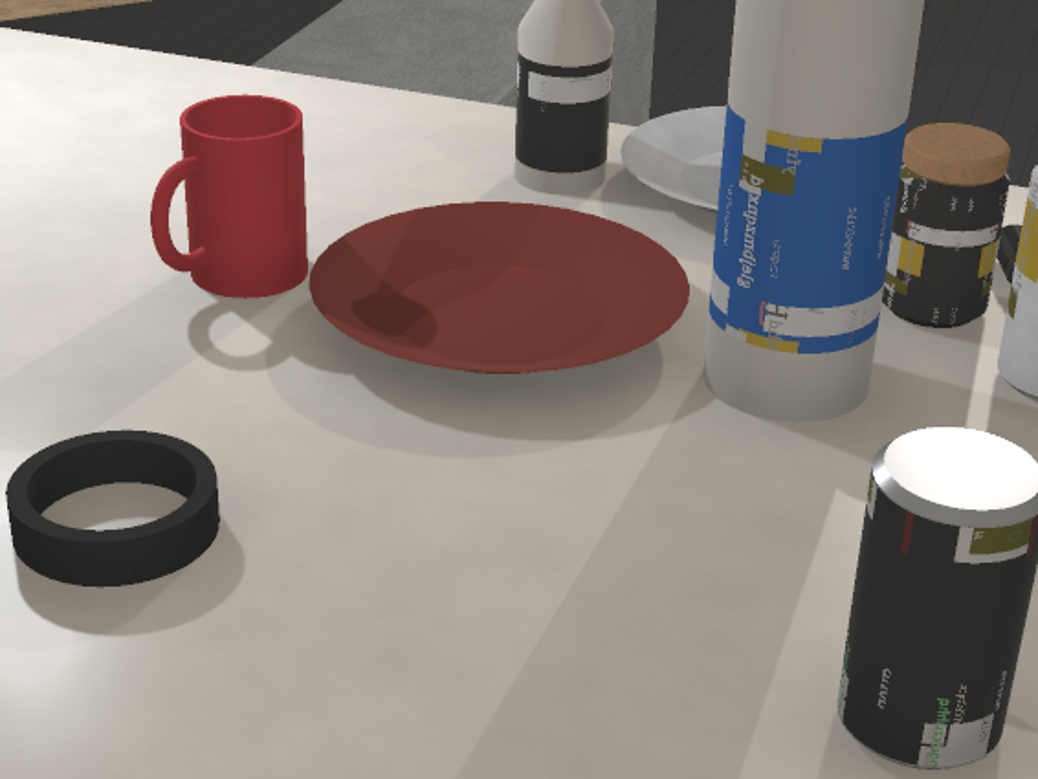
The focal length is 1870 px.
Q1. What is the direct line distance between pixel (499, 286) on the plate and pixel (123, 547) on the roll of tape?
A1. 33.5 cm

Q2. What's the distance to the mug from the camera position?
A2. 103.2 cm

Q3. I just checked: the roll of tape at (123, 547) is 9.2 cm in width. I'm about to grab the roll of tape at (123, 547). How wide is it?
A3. 9.2 cm

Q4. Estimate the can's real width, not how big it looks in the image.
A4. 6.4 cm

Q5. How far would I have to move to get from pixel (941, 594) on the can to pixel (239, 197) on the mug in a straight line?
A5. 50.1 cm

